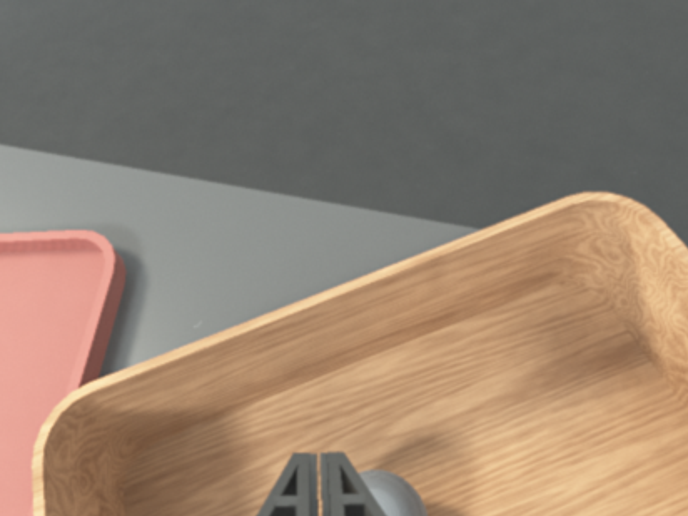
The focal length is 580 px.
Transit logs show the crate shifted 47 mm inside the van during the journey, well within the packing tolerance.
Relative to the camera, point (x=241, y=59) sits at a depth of 1509 mm.
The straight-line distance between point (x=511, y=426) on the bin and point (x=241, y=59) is 1426 mm.
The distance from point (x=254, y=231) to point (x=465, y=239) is 147 mm.
